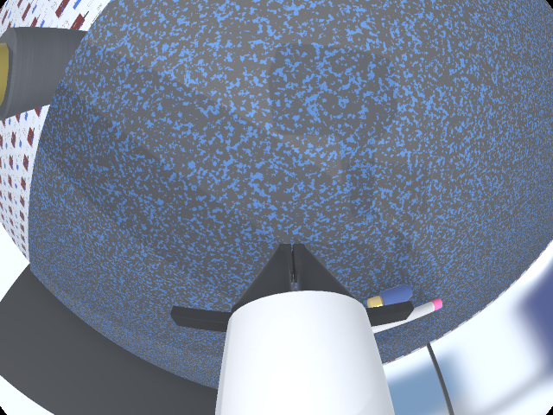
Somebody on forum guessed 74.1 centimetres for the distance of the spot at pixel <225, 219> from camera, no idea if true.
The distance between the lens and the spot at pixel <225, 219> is 12.9 centimetres.
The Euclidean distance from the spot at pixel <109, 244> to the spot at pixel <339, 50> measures 21.7 centimetres.
